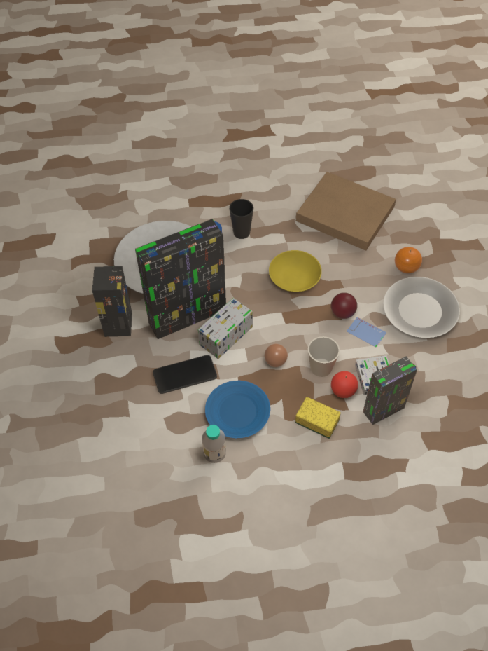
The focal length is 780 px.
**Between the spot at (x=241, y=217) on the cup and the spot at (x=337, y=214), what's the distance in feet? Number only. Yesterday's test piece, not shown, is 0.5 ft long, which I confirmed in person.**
0.9

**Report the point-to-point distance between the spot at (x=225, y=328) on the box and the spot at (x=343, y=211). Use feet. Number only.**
1.7

